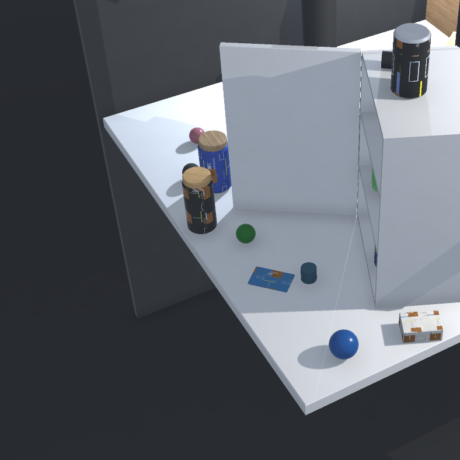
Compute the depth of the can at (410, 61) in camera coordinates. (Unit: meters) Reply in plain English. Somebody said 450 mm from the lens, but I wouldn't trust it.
The range from the camera to the can at (410, 61) is 1.65 meters.

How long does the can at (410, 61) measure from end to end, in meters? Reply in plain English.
The true length of the can at (410, 61), not its pixel size, is 0.13 meters.

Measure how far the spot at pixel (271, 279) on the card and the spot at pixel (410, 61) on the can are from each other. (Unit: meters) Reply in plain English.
Between the spot at pixel (271, 279) on the card and the spot at pixel (410, 61) on the can, the distance is 0.57 meters.

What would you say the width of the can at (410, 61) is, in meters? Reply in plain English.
Measured across, the can at (410, 61) comes to 0.06 meters.

